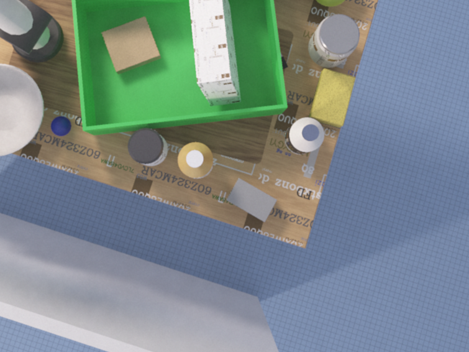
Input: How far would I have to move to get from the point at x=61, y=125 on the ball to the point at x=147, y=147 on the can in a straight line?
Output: 0.2m.
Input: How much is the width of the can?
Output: 0.07m.
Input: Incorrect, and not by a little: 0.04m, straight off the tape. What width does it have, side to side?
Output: 0.04m.
